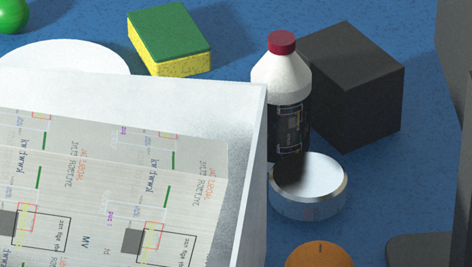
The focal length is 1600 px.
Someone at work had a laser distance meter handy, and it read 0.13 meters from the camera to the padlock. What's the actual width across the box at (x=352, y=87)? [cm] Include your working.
Distance from the camera: about 181.0 cm
Opposite edges: (311, 100), (402, 65)
Span in pixels = sqrt((402 - 311)^2 + (100 - 65)^2) = 97 px
Real span = distance from the camera * span in pixels / focal length = 181.0 * 97 / 1600 = 11.0 cm
